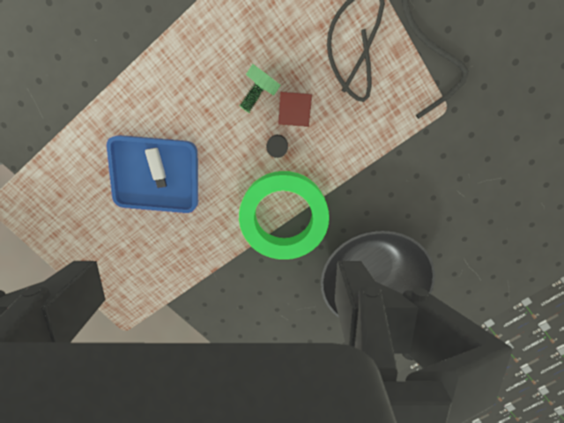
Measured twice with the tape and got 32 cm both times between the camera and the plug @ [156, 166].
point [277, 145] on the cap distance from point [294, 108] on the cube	4 cm
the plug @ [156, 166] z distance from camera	32 cm
